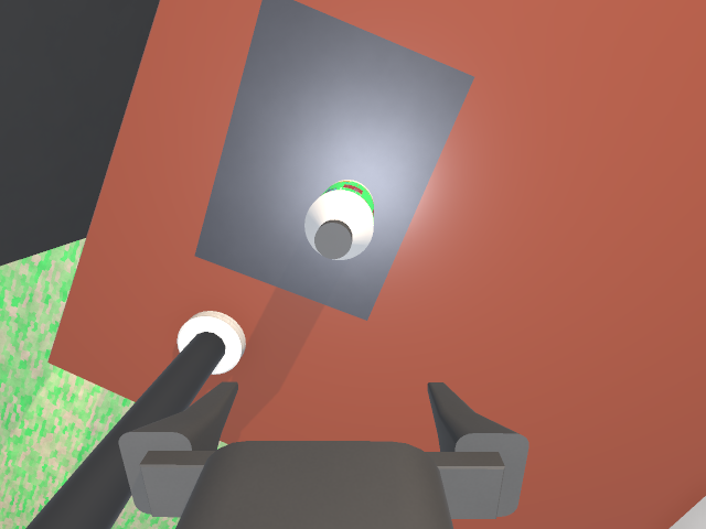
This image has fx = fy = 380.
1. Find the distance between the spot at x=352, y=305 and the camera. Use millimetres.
about 516 millimetres
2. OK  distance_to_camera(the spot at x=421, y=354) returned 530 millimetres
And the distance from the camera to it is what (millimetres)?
530 millimetres
